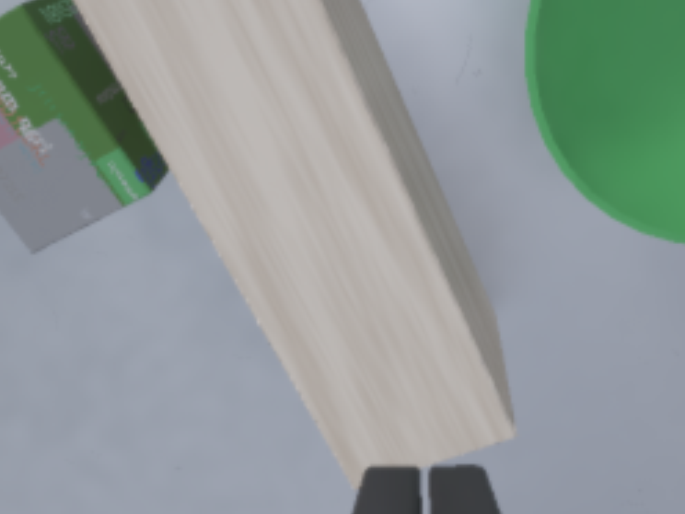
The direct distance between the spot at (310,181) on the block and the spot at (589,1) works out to 116 mm.
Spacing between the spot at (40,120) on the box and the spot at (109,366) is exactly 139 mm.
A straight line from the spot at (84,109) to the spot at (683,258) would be 221 mm long.
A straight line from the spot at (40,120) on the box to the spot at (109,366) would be 139 mm long.
